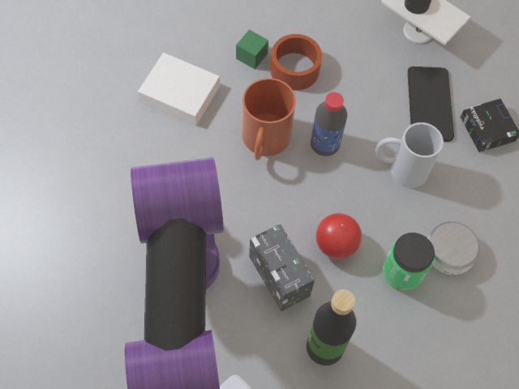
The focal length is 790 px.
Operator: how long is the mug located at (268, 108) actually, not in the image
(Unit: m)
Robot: 0.139
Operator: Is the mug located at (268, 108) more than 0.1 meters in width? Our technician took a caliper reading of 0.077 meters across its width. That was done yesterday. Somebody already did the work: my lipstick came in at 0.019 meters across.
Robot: Nope
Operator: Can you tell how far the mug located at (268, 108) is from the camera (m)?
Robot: 1.298
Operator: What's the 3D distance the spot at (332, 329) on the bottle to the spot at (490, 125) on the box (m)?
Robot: 0.493
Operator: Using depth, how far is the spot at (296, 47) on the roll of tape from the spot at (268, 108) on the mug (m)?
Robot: 0.136
